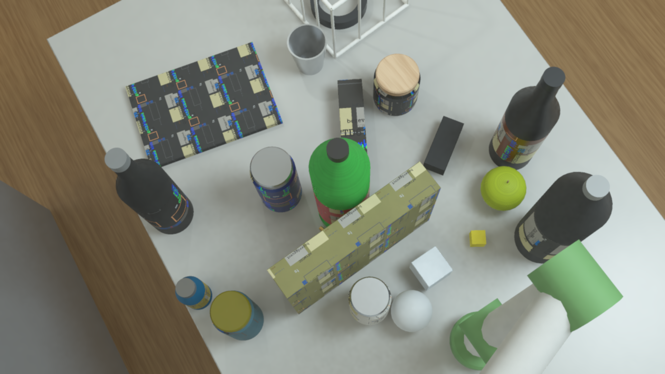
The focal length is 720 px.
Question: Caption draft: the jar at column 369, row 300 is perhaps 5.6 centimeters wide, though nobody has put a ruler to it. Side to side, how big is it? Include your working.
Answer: Depth ~ 109.5 cm
Edge pixels: (348, 300), (391, 300)
Size in the image = 391 - 348 = 43 px
Real size = depth * size in the image / focal length = 109.5 * 43 / 720 = 6.5 cm
